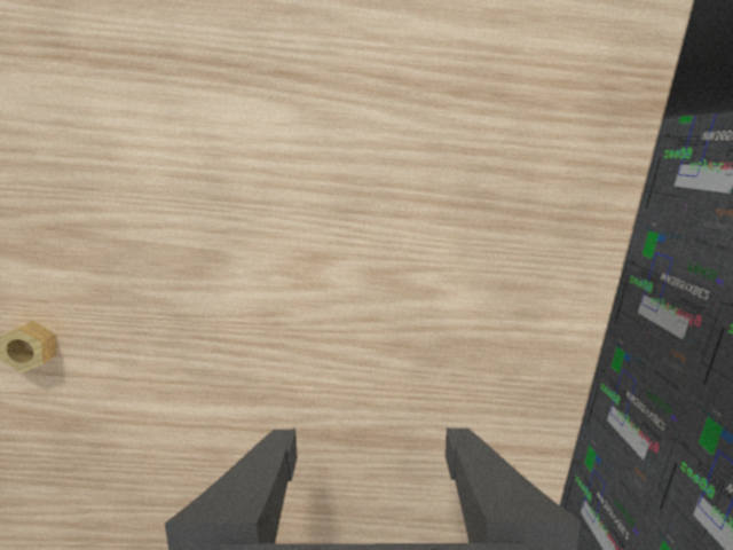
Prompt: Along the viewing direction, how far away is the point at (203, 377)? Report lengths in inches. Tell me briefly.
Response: Estimated at 8.5 inches.

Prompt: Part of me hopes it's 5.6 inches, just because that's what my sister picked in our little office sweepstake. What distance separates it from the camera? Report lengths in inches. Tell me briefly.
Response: Depth: 8.5 inches.

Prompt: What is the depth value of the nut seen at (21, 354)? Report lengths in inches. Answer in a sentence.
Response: I'd say 8 inches.

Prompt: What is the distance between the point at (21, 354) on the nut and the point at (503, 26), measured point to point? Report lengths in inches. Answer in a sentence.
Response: I get 10.2 inches.

